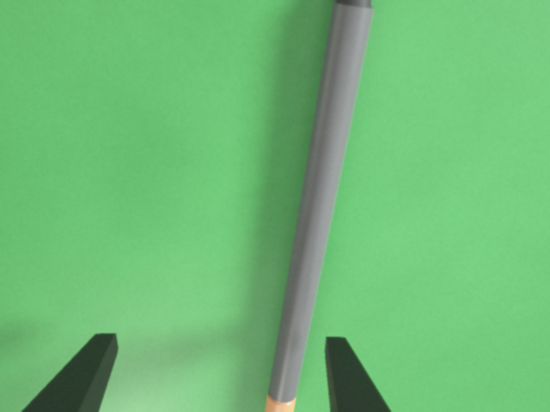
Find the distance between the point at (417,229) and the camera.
0.112 meters
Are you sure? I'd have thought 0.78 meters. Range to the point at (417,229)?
0.112 meters
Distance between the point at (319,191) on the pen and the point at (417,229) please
0.027 meters
